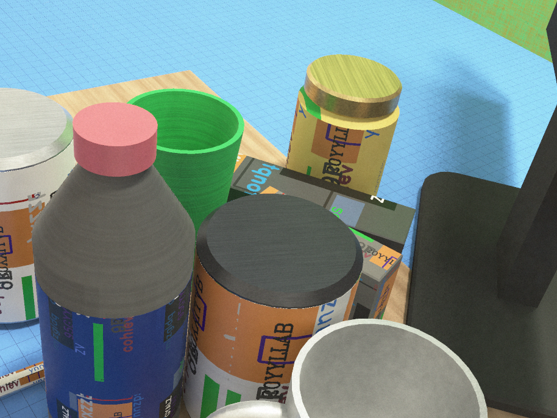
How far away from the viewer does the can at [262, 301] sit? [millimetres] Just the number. 286
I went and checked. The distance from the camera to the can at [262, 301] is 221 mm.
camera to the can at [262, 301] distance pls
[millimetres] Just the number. 221
